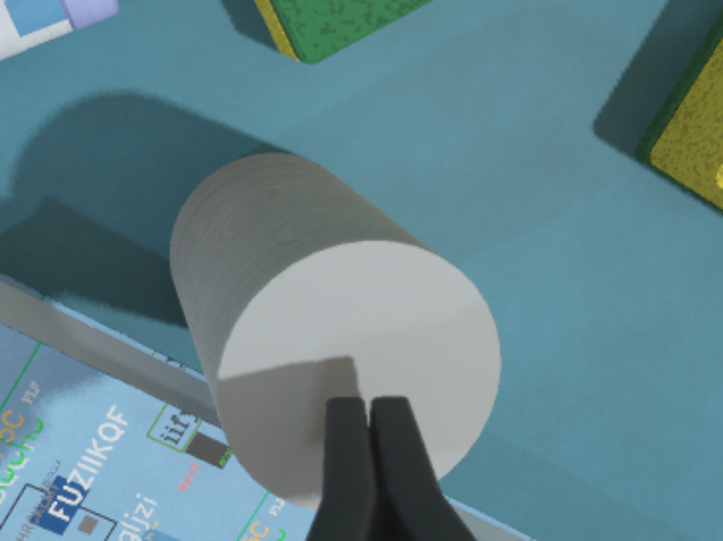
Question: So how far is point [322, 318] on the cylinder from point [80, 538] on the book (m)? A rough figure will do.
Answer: 0.09 meters

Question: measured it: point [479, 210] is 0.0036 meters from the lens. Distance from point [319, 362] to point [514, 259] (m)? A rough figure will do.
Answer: 0.11 meters

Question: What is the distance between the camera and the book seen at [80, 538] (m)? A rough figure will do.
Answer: 0.21 meters

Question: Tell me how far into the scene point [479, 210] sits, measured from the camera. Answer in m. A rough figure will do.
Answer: 0.0036 meters can't be right. It looks like about 0.25 meters.

